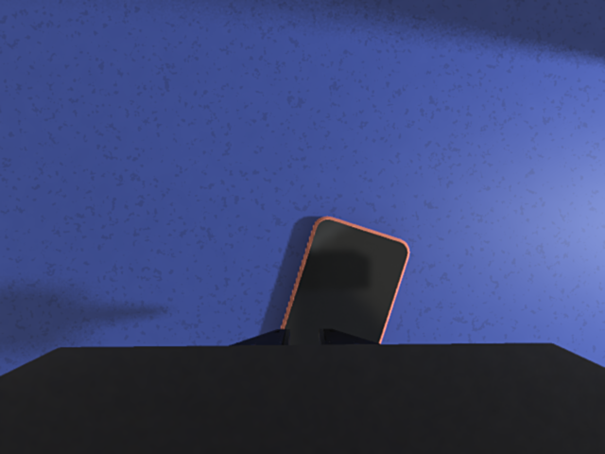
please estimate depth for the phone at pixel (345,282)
About 175 mm

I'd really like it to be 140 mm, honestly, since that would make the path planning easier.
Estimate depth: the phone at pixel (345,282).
About 175 mm

